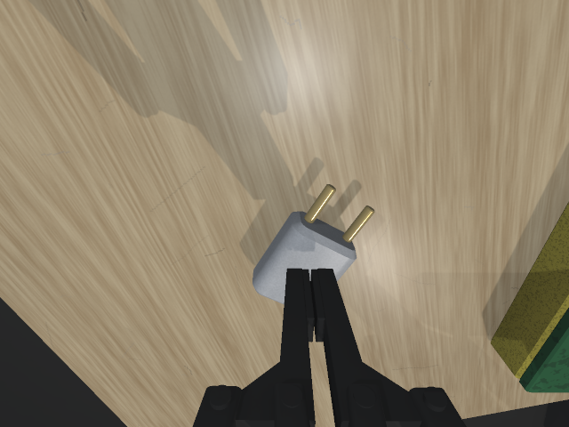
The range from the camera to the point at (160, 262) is 143 mm.
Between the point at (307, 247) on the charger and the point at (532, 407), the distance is 1963 mm.
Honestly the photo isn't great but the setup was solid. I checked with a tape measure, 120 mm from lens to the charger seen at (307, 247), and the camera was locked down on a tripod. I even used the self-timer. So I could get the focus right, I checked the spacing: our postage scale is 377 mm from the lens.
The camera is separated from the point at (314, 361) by 182 mm.
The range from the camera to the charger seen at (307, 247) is 120 mm.
